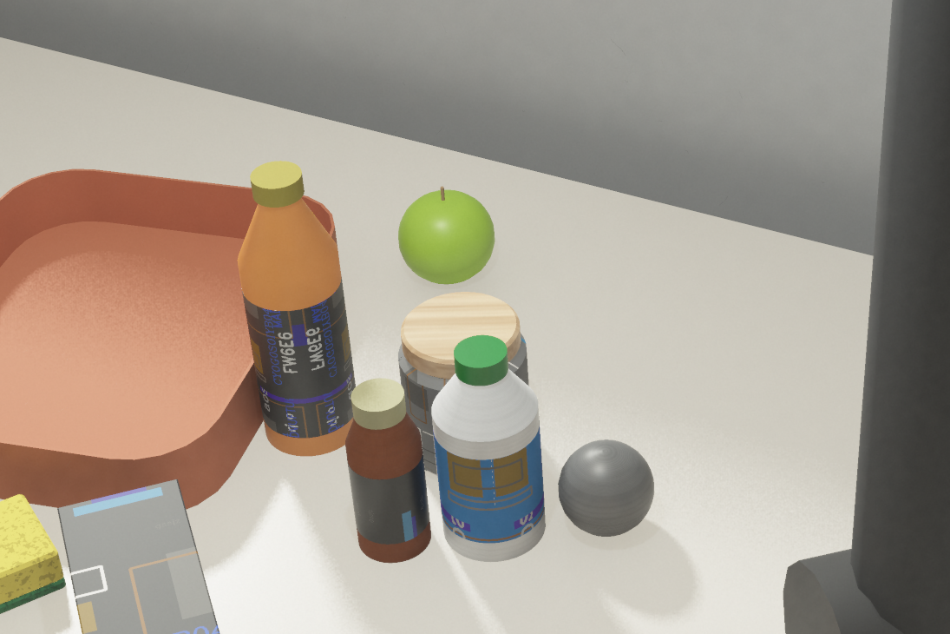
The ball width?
5cm.
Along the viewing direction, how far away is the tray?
136cm.
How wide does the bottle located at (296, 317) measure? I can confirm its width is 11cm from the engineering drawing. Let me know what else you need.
11cm.
